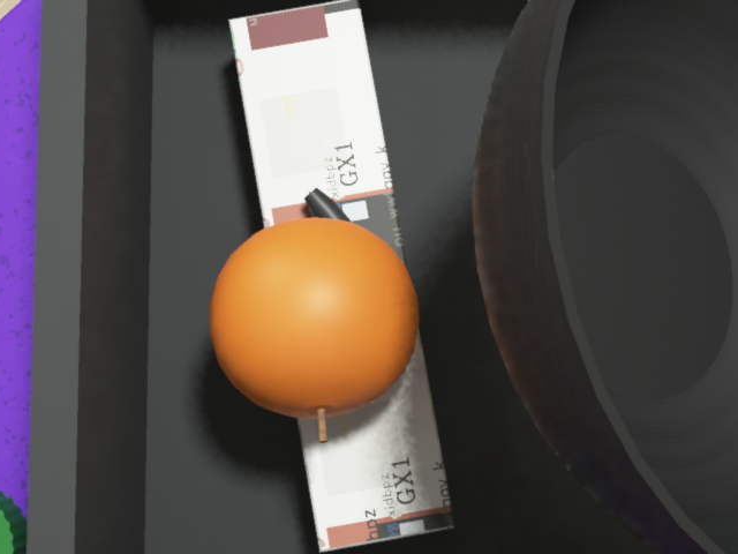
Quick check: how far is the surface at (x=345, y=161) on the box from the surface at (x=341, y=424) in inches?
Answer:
It comes to 3.6 inches.
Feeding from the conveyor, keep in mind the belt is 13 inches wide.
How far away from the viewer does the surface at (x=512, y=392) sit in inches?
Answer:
Estimated at 18.8 inches.
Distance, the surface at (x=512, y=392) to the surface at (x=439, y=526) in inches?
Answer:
That's roughly 2.7 inches.
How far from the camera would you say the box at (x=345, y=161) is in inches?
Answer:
The box at (x=345, y=161) sits about 17.6 inches away.
